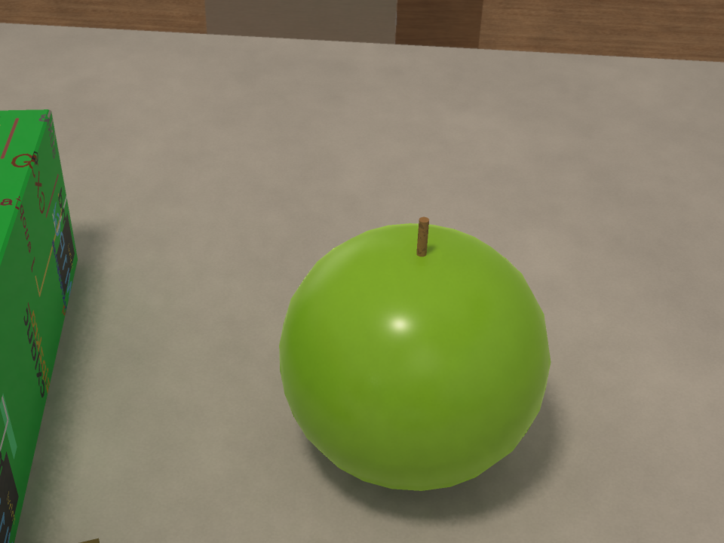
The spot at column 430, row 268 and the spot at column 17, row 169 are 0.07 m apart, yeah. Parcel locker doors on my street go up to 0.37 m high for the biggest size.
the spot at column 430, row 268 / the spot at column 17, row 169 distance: 0.07 m.
